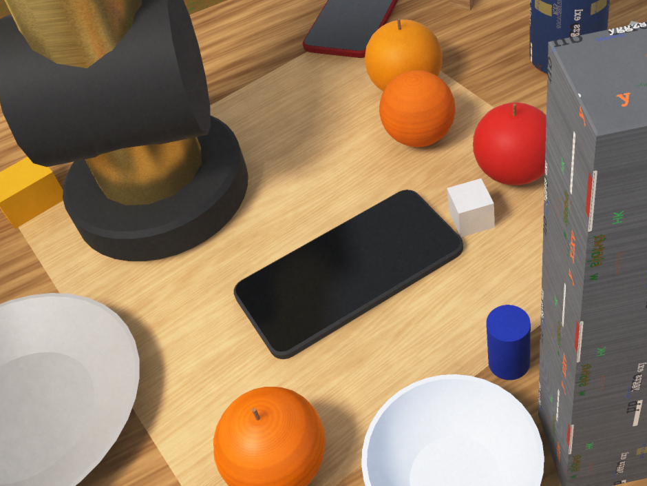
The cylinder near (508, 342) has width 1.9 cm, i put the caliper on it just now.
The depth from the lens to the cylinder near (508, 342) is 37.5 cm.
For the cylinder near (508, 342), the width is 1.9 cm.
